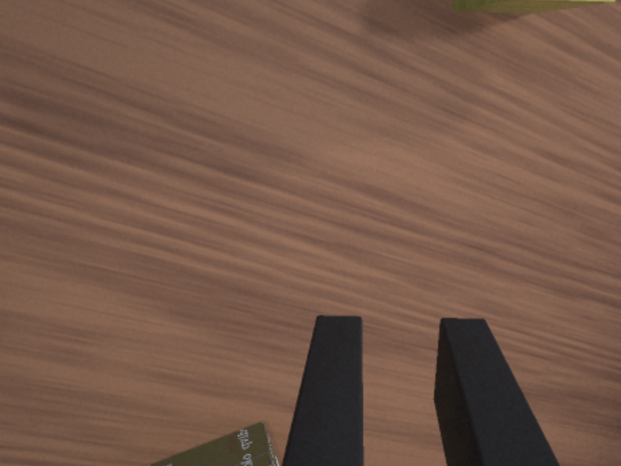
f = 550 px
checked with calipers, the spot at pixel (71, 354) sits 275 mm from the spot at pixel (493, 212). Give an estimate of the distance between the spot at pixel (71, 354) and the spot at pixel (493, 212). 275 mm.
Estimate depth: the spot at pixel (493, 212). 358 mm.
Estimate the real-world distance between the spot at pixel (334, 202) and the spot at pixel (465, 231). 94 mm.
